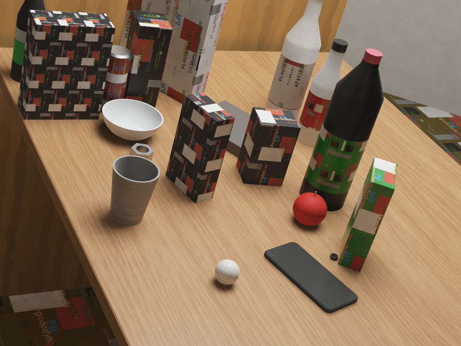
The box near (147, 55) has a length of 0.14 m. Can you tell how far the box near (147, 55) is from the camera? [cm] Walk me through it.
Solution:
Physical size = 14.0 cm (as stated)
Edge pixels: (137, 100), (154, 12)
Apparent size = √((154 - 137)² + (100 - 12)²) = 90 px
Focal length ≈ 850 px
Depth = focal length · physical size / apparent size = 850 · 14.0 / 90 = 132.2 cm
